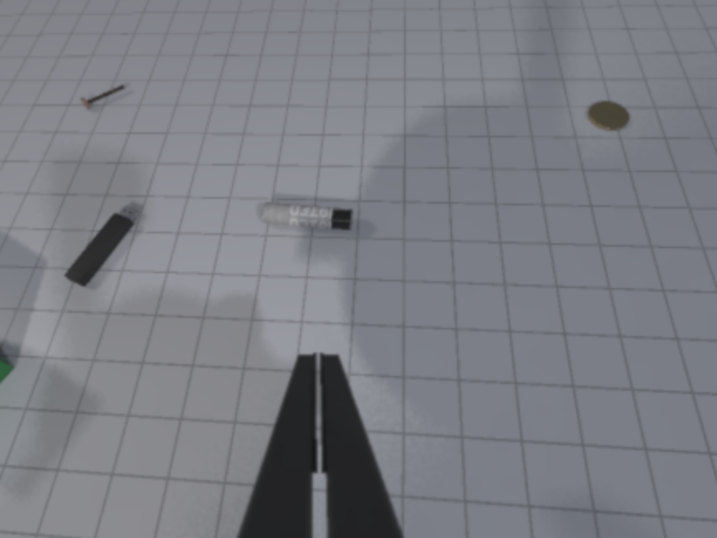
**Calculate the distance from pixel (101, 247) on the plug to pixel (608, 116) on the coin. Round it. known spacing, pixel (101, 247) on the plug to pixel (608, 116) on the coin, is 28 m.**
It looks closer to 28 cm, so I'd double-check that 28 m.

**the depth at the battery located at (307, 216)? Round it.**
22 cm

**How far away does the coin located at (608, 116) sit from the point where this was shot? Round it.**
26 cm

